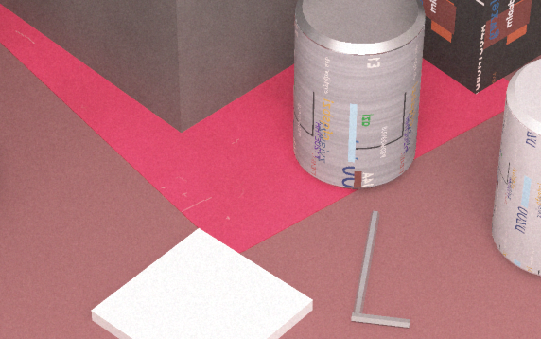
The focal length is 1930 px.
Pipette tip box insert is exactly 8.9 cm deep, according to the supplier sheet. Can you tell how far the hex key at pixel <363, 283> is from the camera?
The camera sees the hex key at pixel <363, 283> at a depth of 108.1 cm.
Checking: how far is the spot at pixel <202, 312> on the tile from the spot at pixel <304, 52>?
Measured point to point, the spot at pixel <202, 312> on the tile and the spot at pixel <304, 52> are 15.8 cm apart.
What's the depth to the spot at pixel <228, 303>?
Relative to the camera, the spot at pixel <228, 303> sits at a depth of 106.6 cm.
